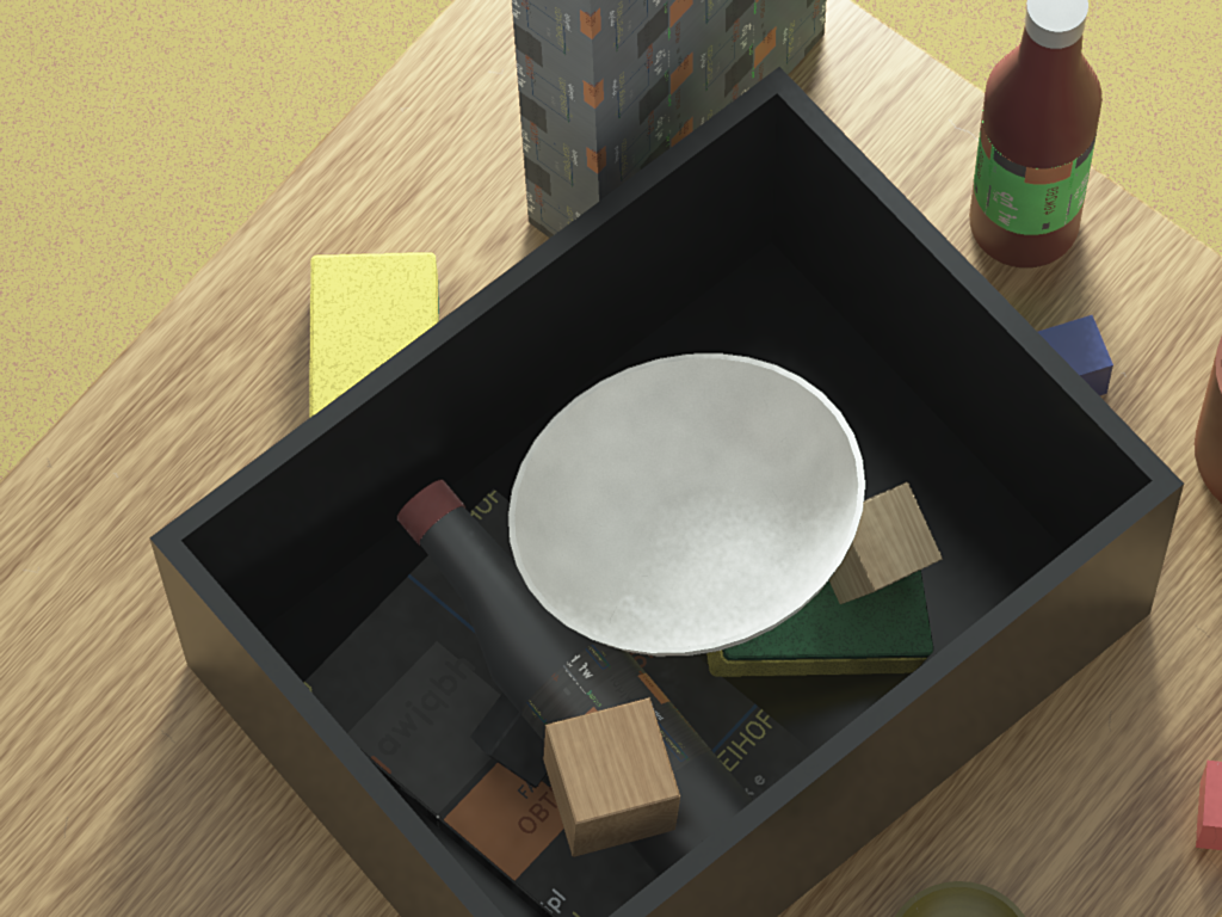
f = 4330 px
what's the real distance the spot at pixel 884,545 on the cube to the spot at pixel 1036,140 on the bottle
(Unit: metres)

Roughly 0.22 metres.

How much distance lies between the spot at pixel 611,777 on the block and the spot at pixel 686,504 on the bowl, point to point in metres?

Roughly 0.19 metres.

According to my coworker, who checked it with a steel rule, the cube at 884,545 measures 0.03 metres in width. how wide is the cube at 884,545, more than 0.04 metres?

No.

